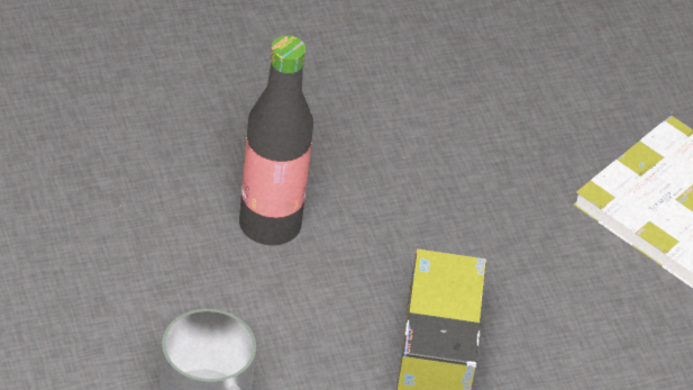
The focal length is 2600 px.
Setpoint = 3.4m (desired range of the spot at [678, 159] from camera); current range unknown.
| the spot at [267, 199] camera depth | 2.4m. |
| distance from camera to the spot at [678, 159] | 2.6m. |
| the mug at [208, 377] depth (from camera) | 2.3m. |
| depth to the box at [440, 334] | 2.3m. |
